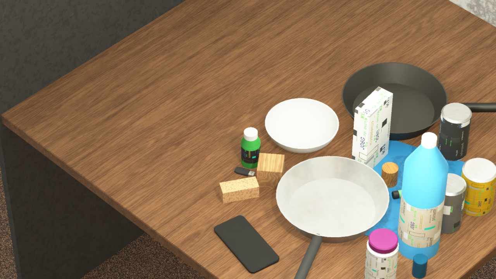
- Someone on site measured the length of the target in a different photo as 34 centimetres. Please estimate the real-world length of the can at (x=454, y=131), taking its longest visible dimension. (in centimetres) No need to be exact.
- 13 centimetres
